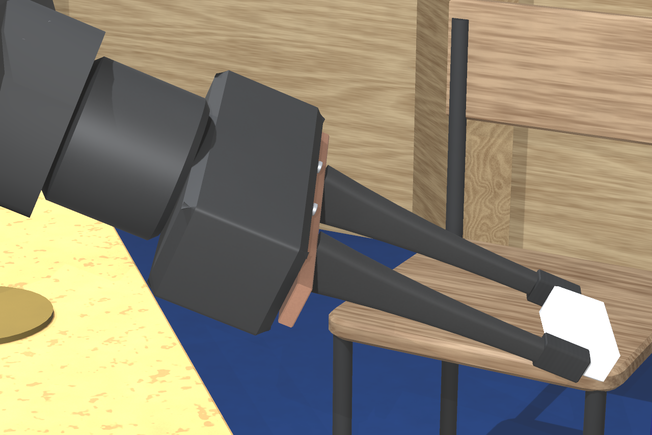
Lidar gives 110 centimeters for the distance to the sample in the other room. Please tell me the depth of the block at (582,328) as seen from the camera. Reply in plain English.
About 68.7 centimeters.
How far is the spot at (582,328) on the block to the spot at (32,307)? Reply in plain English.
The distance is about 54.3 centimeters.
